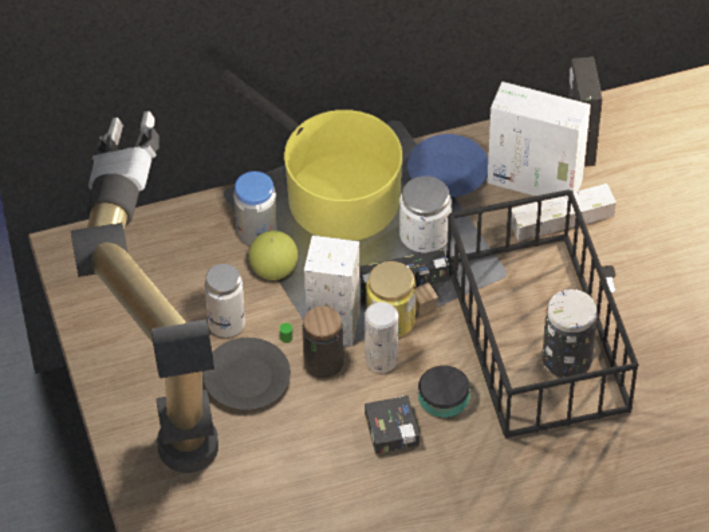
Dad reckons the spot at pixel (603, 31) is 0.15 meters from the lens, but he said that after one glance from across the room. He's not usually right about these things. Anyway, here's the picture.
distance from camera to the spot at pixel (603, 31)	4.95 meters
